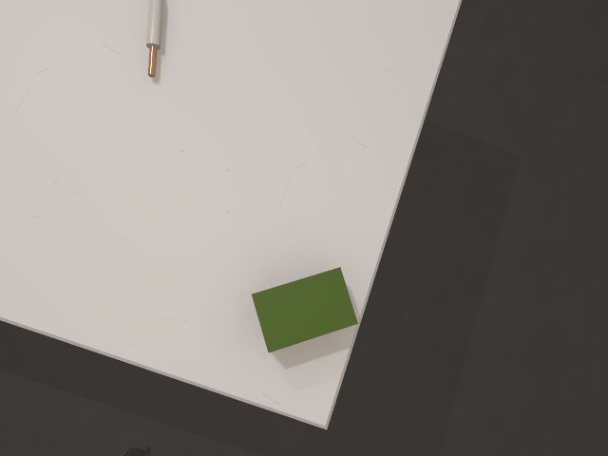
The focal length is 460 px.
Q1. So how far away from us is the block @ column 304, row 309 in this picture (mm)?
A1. 231

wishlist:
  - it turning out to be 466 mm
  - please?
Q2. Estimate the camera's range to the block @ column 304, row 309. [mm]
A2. 231

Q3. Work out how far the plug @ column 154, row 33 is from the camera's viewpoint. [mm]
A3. 260

